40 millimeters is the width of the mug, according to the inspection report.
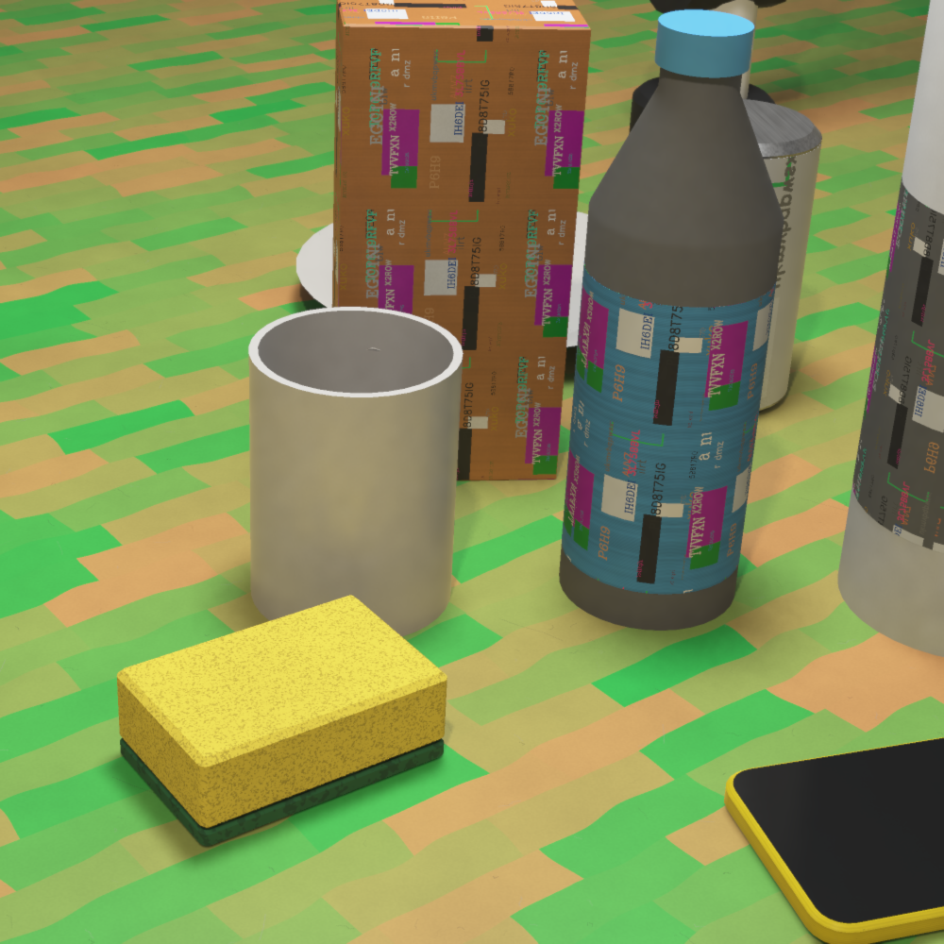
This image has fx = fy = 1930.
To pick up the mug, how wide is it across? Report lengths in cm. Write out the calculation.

Actual size ~ 4.0 cm (given)
There's nothing to calculate: the width is 4.0 cm.
